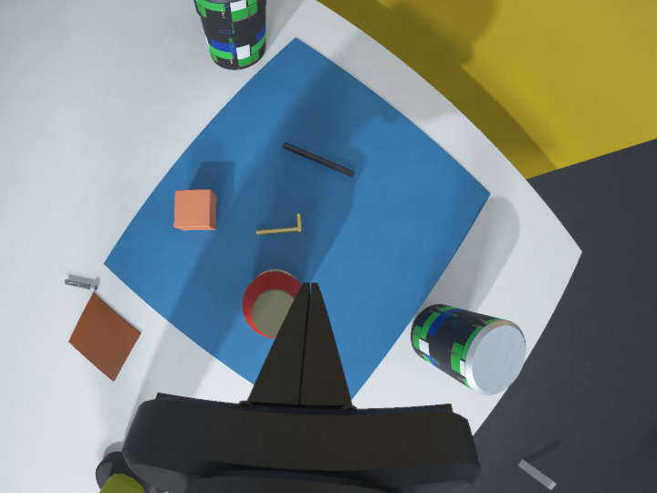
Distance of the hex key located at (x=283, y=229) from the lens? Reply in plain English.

I'd say 32.8 centimeters.

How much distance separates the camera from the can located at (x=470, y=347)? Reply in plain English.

That's 23.6 centimeters.

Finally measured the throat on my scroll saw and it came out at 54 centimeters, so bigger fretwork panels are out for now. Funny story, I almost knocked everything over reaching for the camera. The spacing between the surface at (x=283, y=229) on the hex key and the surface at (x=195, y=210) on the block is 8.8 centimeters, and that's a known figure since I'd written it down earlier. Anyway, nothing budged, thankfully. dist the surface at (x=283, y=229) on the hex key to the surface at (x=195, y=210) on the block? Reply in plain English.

The answer is 8.8 centimeters.

